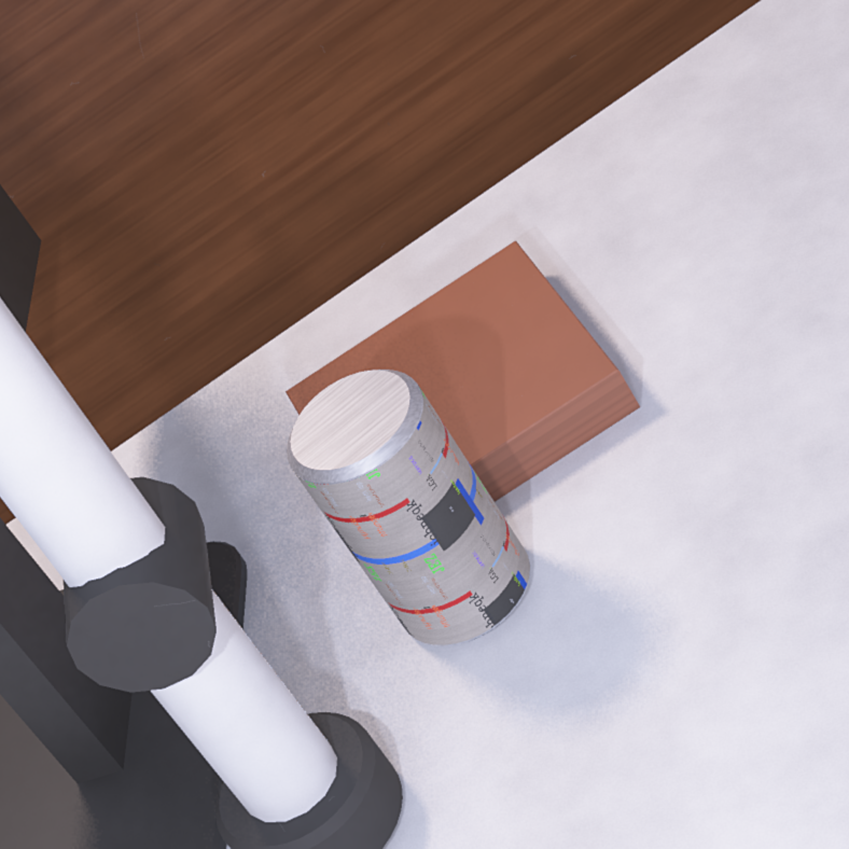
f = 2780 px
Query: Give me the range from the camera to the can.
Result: 3.9 feet.
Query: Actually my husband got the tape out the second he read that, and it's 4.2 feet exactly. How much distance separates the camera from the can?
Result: 4.2 feet.
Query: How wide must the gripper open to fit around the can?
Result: 0.2 feet.
